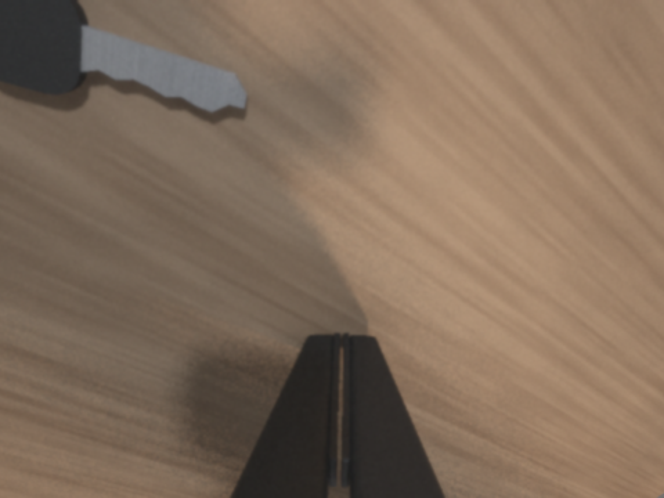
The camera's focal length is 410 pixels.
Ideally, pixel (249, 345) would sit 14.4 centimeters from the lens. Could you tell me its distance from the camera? 12 centimeters
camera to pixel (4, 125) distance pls 8.4 centimeters
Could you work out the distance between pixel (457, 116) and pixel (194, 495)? 15.9 centimeters
